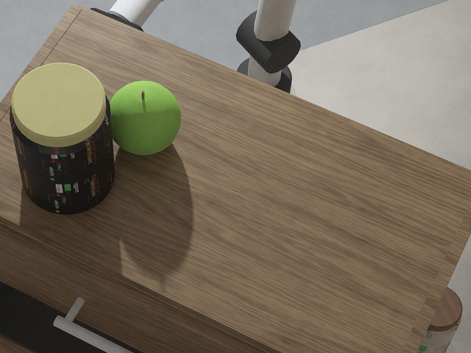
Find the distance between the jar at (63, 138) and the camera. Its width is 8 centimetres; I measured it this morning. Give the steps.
True size: about 8.0 cm (your figure)
Endpoints: (14, 142), (111, 134)
Size in the image = sqrt((111 - 14)^2 + (142 - 134)^2) = 97 px
Focal length: about 1190 px
Depth = focal length * true size / size in the image = 1190 * 8.0 / 97 = 98.1 cm
